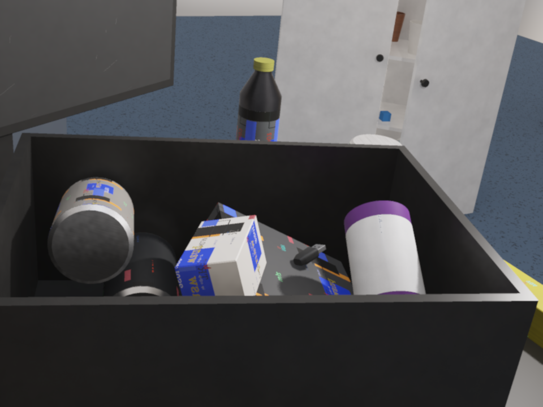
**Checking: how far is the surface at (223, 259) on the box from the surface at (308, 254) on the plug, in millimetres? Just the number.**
169

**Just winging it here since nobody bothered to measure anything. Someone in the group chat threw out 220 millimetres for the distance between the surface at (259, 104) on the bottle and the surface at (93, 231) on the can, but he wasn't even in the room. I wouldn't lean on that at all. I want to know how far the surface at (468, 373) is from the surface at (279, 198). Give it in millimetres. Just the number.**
306

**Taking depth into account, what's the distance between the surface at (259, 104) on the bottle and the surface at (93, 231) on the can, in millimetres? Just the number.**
474

